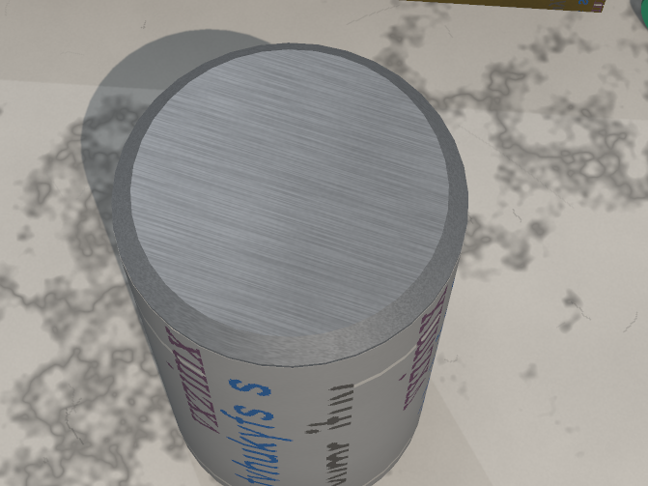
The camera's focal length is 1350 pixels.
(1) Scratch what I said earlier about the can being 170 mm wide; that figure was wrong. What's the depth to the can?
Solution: 240 mm.
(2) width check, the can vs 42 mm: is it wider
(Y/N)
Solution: Y.
